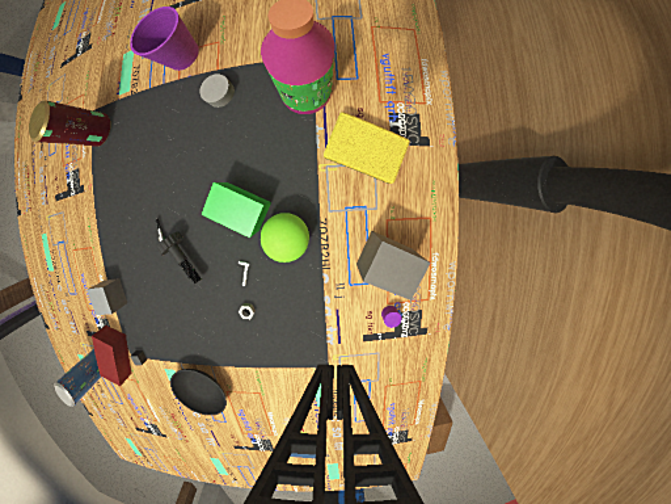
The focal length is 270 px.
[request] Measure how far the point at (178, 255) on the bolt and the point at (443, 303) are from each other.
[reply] Estimated: 14.7 inches.
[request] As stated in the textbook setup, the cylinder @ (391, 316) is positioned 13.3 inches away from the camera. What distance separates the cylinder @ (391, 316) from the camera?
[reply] I'll go with the given 13.3 inches.
